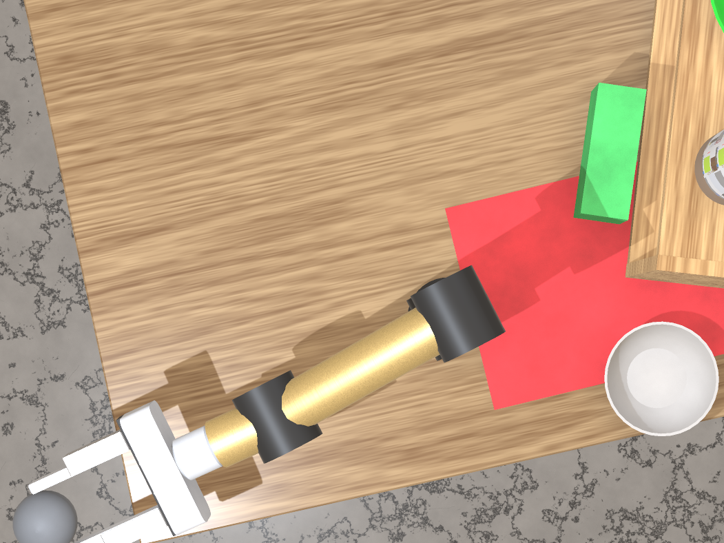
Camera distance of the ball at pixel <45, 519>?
The distance between the lens and the ball at pixel <45, 519> is 1.76 m.
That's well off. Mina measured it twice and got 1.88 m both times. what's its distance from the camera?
The camera sees the ball at pixel <45, 519> at a depth of 1.88 m.
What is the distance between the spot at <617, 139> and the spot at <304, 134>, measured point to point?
As the crow flies, the spot at <617, 139> to the spot at <304, 134> is 0.38 m.
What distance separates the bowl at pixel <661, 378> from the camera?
The distance between the lens and the bowl at pixel <661, 378> is 2.06 m.
